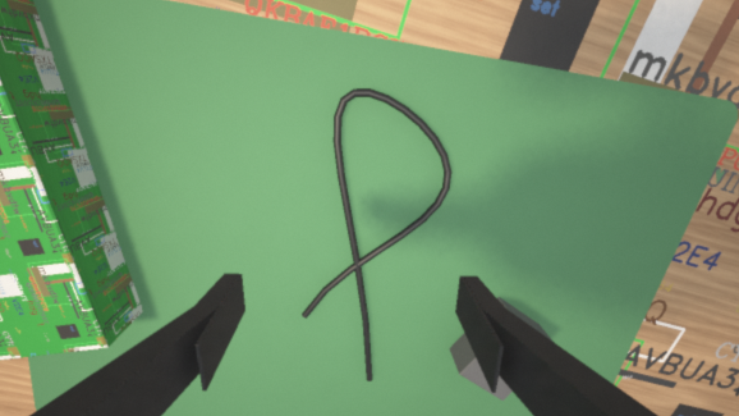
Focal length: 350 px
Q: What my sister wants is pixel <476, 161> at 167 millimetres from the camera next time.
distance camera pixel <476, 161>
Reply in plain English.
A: Depth: 203 millimetres.
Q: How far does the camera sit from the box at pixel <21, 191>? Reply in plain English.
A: Close to 159 millimetres.
